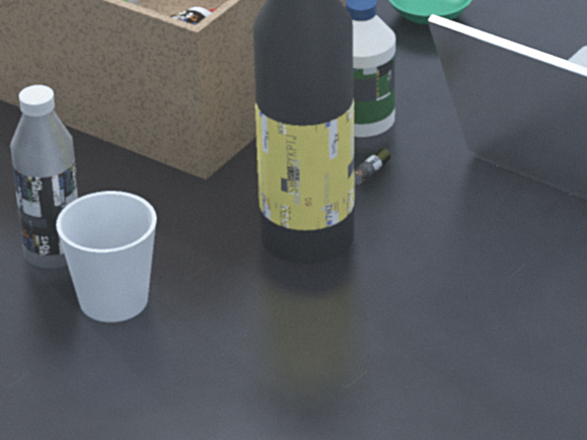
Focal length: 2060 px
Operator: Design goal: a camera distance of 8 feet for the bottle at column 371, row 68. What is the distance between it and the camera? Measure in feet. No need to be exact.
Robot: 7 feet
